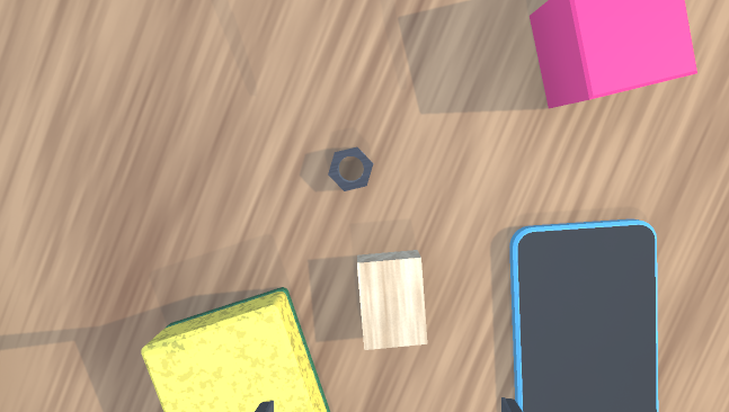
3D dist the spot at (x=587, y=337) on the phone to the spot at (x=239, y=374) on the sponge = 0.17 m
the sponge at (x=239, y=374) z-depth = 0.22 m
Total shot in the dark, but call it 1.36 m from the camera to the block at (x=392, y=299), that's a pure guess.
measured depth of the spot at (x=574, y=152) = 0.24 m
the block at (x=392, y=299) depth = 0.23 m
